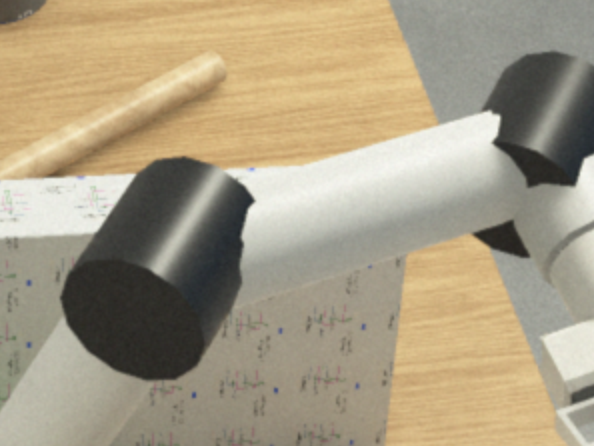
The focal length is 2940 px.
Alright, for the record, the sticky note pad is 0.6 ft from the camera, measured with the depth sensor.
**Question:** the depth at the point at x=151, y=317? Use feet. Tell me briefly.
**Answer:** 4.6 ft.

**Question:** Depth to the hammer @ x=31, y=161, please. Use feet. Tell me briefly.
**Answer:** About 6.7 ft from the camera.

